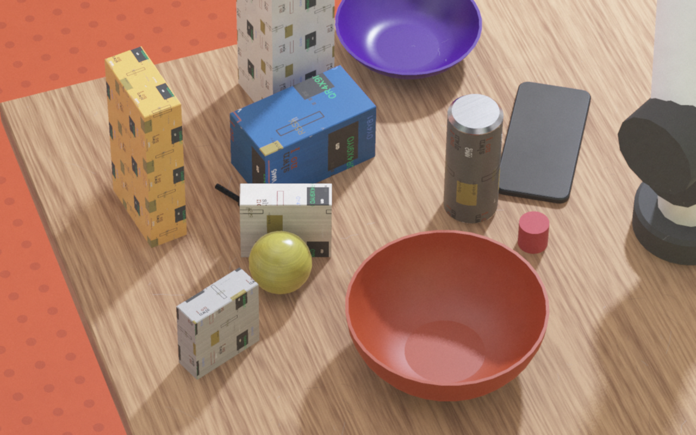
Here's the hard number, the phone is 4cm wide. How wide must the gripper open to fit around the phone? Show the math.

True size ~ 4.0 cm (from the question)
There's nothing to calculate: the width is 4.0 cm.
